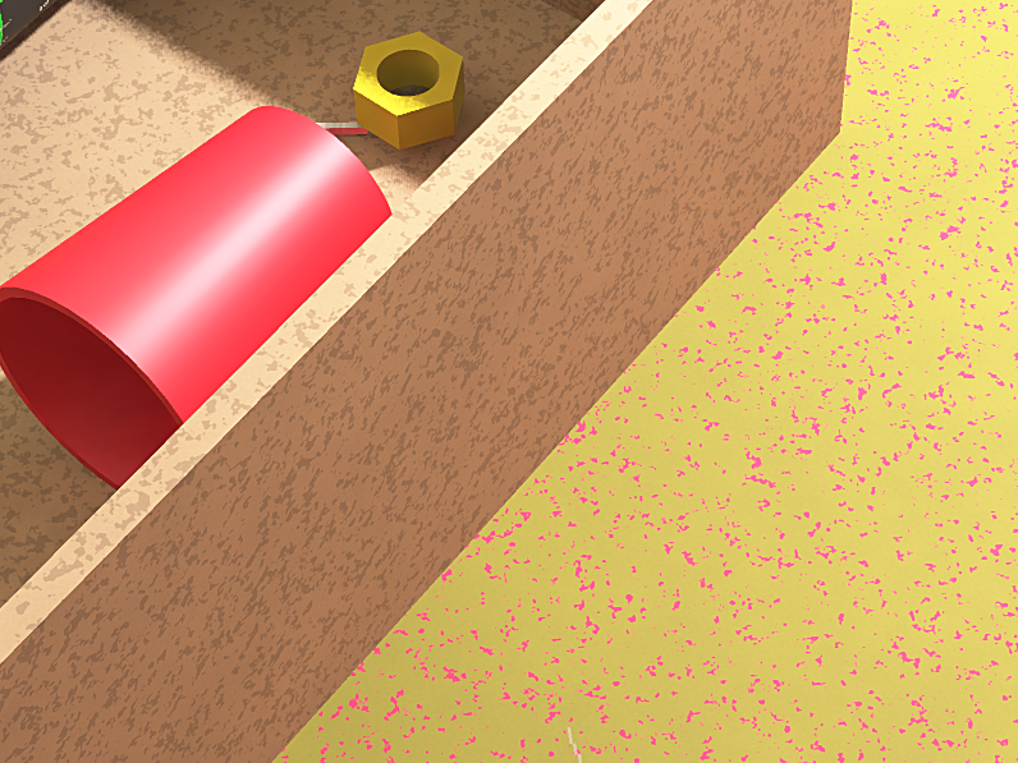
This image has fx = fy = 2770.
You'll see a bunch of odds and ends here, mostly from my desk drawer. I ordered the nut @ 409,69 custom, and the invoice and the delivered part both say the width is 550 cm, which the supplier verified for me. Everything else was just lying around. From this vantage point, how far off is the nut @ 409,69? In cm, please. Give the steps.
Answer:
550 cm can't be right, so I'll go by the picture.
Real size ≈ 2.8 cm
Endpoints: (355, 96), (463, 84)
Size in pixels = √((463 - 355)² + (96 - 84)²) = 109 px
Depth = focal length · real size / size in pixels = 2770 · 2.8 / 109 = 71.2 cm
